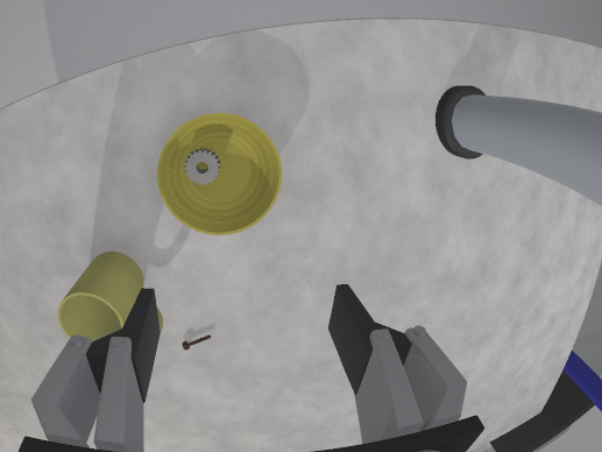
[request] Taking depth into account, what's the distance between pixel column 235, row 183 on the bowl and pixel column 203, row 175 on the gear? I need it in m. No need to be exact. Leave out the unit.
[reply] 0.04
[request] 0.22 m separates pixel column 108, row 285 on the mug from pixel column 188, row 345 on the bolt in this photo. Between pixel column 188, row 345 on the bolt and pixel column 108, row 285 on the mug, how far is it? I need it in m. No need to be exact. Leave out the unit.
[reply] 0.22
